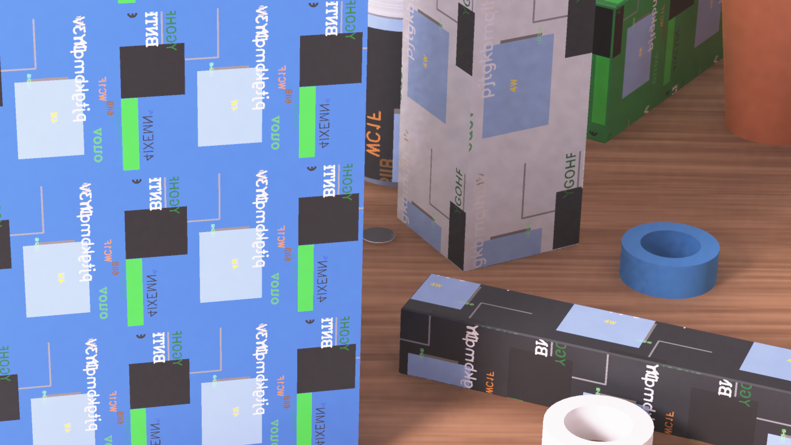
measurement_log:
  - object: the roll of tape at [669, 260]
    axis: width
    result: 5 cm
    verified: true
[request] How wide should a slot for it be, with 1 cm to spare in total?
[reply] Going by the figure you gave, it's 6 cm.
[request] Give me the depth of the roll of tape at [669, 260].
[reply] 119 cm.
